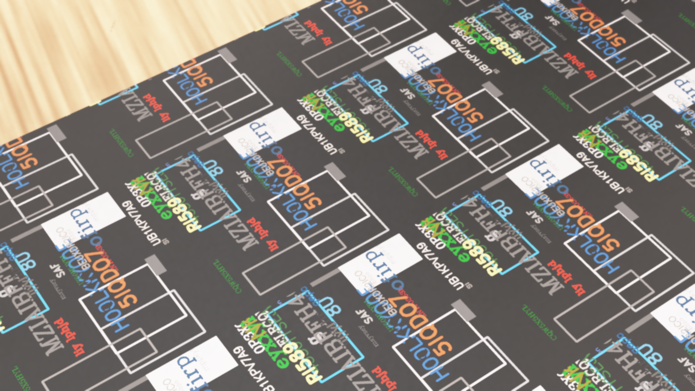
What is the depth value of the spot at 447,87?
Approximately 13.5 inches

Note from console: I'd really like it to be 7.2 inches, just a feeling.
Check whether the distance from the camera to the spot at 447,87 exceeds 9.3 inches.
Yes

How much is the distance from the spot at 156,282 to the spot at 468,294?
Approximately 3 inches

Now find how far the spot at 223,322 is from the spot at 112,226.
Approximately 1.7 inches

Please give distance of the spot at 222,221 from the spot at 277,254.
Approximately 0.7 inches

